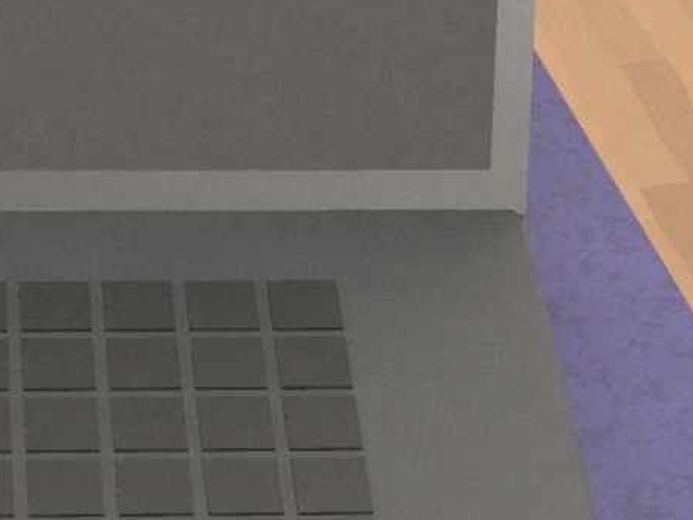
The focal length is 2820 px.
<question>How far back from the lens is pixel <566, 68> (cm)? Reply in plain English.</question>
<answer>Pixel <566, 68> has a depth from the camera of 221.5 centimetres.</answer>
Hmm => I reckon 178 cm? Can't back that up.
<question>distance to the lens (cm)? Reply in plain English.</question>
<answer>Measured from the camera, pixel <566, 68> is 221.5 centimetres away.</answer>
